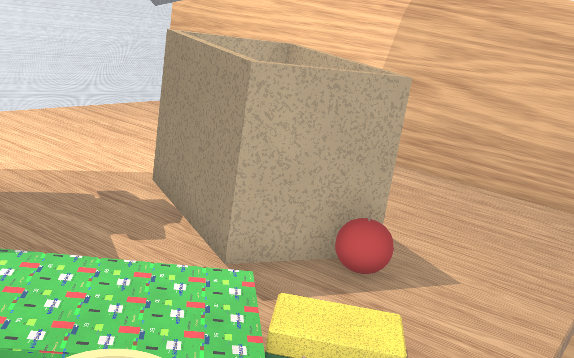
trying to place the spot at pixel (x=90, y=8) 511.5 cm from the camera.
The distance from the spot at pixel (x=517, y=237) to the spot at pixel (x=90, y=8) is 344.8 cm.
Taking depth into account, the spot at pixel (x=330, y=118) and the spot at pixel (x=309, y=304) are 22.2 cm apart.
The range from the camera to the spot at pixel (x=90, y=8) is 385.5 cm.
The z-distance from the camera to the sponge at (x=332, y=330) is 53.7 cm.
